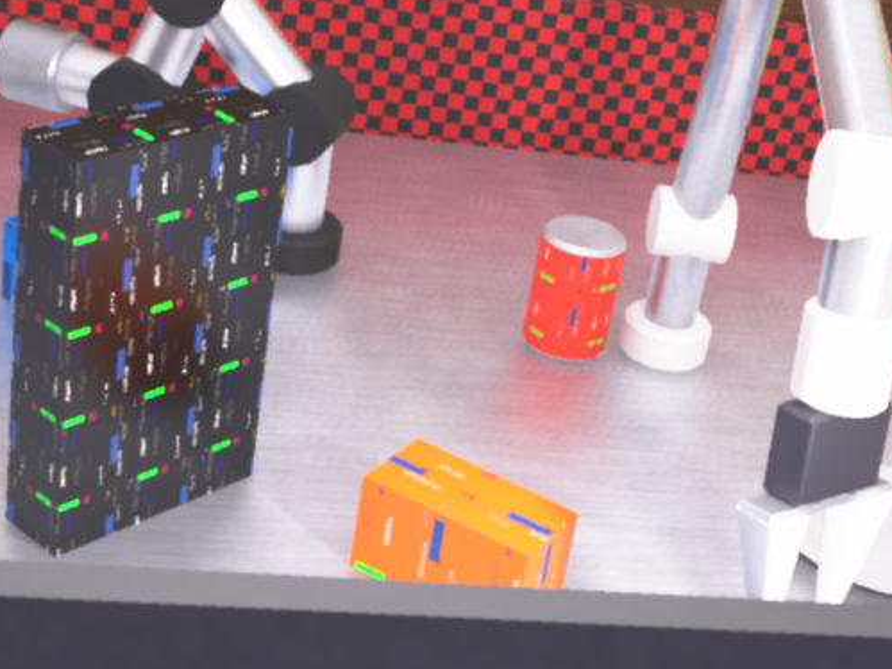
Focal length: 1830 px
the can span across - 0.2 ft
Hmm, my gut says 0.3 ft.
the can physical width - 0.2 ft
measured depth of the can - 5.1 ft
